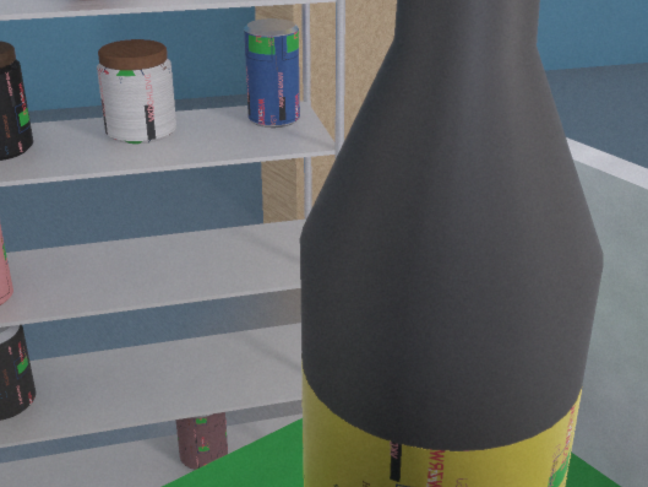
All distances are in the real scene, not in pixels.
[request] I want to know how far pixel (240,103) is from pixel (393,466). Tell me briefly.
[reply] Around 3134 millimetres, point to point.
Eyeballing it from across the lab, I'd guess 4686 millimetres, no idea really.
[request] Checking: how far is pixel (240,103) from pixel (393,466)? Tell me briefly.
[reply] Roughly 3134 millimetres in a straight line.
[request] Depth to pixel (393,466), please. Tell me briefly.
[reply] Roughly 213 millimetres from the viewpoint.
